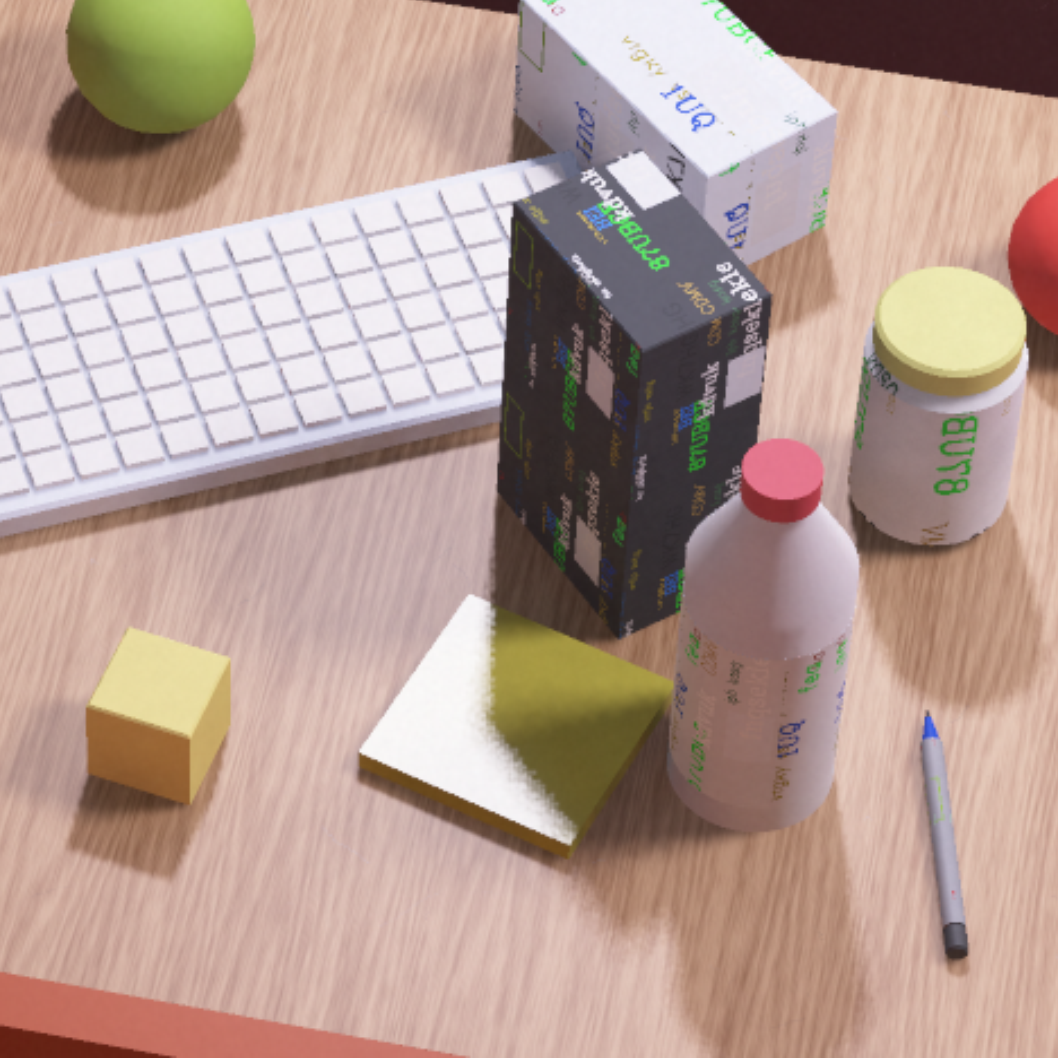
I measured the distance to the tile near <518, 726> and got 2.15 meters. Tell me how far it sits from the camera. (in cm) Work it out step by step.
Distance from the camera ~ 215.0 cm (your figure)
No estimate is needed, so the answer is 215.0 cm.
